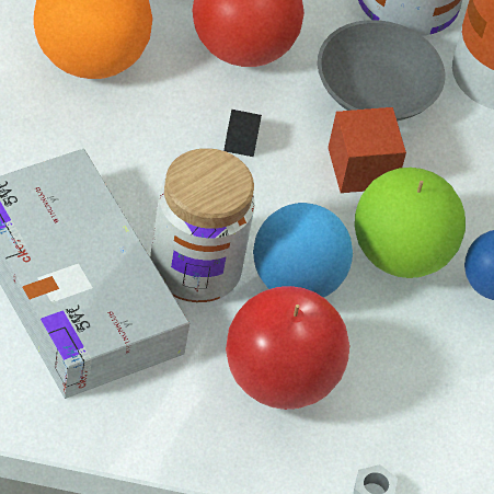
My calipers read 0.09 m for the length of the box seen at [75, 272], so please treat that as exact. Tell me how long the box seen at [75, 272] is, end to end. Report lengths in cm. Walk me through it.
Physical size: about 9.0 cm (from the question)
No estimate is needed, so the answer is 9.0 cm.
